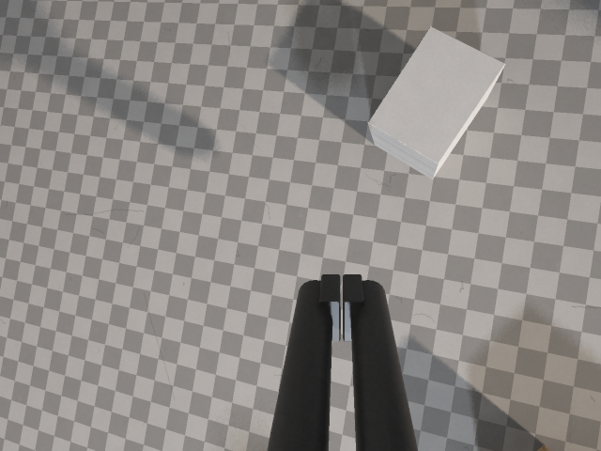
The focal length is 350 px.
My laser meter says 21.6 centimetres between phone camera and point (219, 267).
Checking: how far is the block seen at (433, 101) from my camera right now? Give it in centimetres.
14.9
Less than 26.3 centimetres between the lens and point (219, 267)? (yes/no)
Yes
